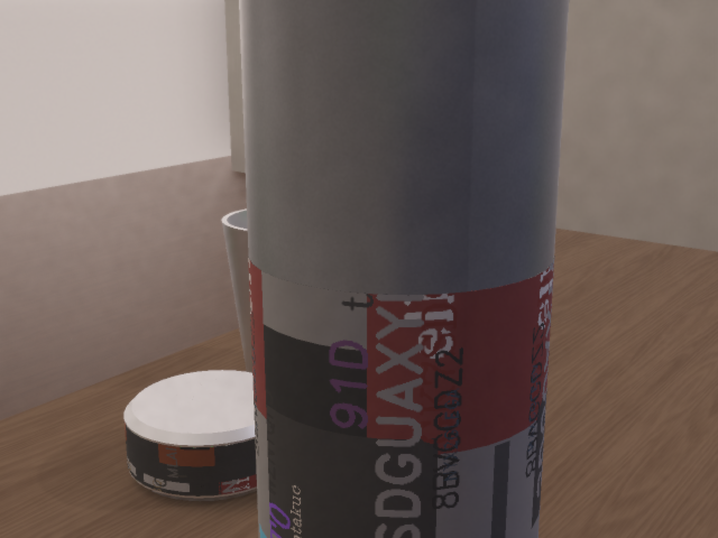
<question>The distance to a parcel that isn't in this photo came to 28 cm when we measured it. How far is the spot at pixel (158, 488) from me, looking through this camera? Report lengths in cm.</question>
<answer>42.5 centimetres.</answer>
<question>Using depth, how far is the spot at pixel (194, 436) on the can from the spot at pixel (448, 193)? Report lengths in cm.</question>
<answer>24.2 centimetres.</answer>
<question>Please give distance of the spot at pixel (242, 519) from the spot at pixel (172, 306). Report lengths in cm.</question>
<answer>279.4 centimetres.</answer>
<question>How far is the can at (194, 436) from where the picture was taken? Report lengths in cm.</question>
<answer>41.5 centimetres.</answer>
